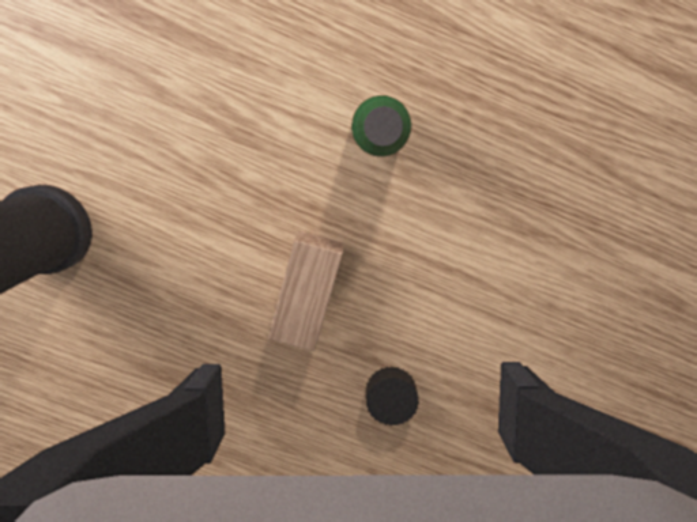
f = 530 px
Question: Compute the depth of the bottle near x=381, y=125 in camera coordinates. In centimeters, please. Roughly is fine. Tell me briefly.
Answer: Roughly 42 cm from the viewpoint.

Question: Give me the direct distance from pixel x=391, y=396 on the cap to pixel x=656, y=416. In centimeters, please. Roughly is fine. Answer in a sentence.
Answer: I get 30 cm.

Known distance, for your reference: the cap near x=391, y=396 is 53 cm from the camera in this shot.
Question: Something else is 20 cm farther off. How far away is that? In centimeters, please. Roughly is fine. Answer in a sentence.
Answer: It works out to 73 cm.

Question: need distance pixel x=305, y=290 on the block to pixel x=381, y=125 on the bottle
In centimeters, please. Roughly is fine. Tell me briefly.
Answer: Straight line: 17 cm.

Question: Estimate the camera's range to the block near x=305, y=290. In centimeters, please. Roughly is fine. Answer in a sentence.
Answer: That's 48 cm.

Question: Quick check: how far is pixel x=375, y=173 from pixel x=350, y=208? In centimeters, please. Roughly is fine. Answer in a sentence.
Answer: I get 4 cm.

